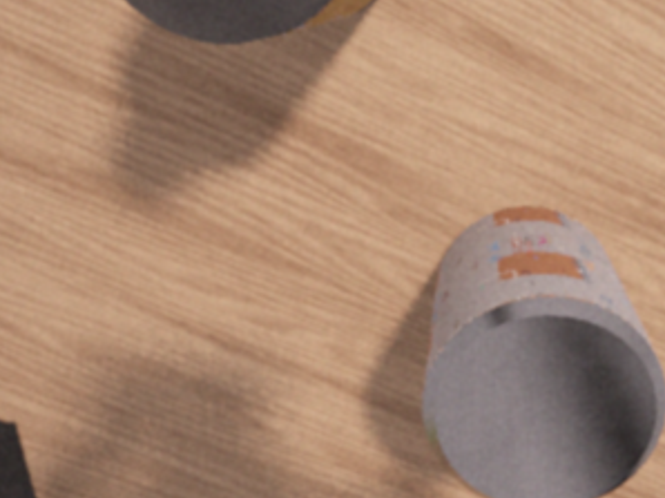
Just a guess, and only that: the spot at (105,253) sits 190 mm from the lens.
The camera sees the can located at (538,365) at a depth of 222 mm.
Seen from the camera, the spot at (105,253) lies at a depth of 356 mm.
